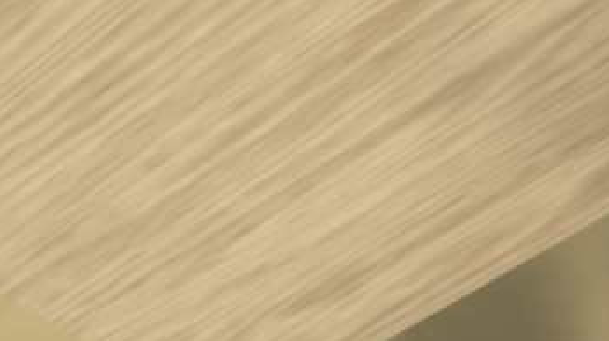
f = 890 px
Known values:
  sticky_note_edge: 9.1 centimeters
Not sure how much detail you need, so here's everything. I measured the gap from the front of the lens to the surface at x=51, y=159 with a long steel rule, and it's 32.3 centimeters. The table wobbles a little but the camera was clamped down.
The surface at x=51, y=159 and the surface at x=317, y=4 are 11.3 centimeters apart.
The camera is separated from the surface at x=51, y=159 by 32.3 centimeters.
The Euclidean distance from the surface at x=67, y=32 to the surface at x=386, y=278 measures 17.7 centimeters.
